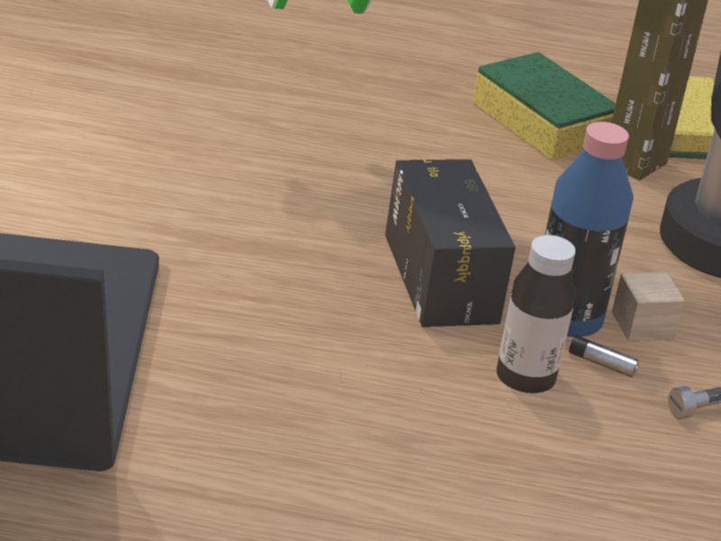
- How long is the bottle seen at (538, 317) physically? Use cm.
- Around 11.6 cm.
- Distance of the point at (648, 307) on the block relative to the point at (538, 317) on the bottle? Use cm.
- Around 12.4 cm.
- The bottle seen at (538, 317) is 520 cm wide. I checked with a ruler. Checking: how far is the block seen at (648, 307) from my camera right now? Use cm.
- Around 125.6 cm.
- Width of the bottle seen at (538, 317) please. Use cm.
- About 4.3 cm, going by the photo. Is 520 cm a typo?
